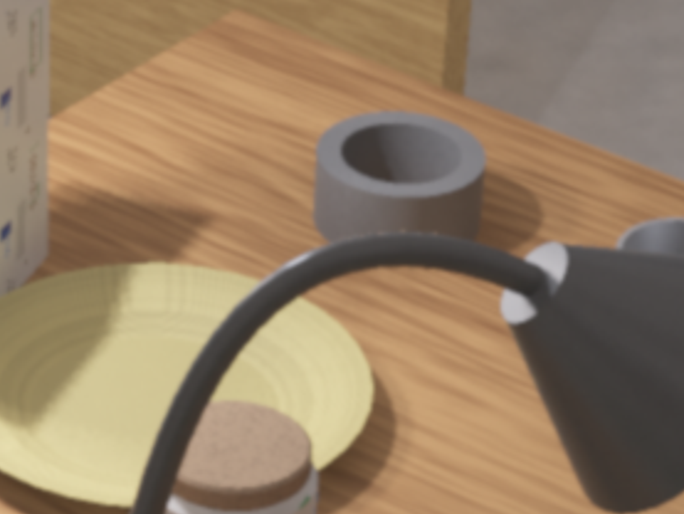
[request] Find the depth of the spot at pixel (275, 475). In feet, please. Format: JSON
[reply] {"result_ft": 5.6}
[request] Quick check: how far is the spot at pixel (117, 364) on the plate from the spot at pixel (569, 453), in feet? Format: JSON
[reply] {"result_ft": 1.8}
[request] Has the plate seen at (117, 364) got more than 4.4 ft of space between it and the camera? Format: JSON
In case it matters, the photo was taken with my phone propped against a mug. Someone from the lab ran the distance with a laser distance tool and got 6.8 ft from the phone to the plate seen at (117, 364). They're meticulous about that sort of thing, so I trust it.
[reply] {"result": true}
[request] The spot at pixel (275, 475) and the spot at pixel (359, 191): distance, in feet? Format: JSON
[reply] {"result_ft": 1.4}
